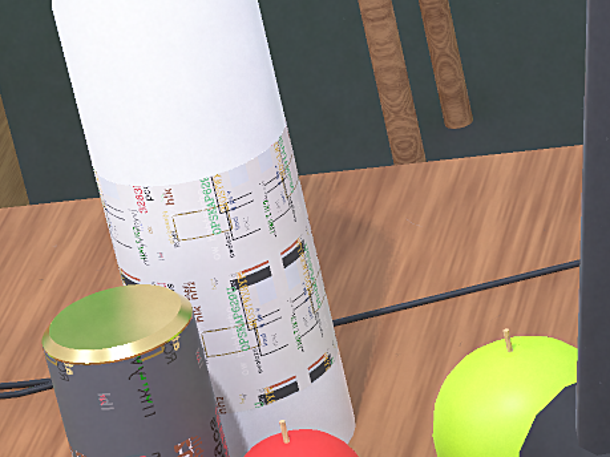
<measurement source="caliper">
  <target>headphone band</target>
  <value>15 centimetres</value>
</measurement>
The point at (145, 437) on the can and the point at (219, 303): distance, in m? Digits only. 0.09
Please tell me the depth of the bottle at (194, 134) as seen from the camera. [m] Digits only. 1.68
